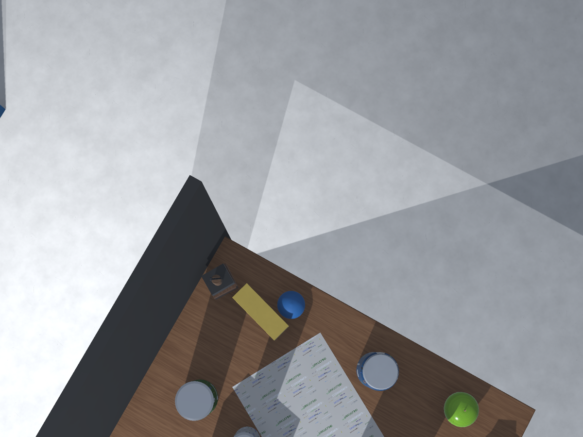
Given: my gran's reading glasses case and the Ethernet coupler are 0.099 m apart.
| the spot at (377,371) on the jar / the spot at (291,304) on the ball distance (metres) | 0.22 |
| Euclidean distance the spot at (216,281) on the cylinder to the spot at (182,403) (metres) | 0.24 |
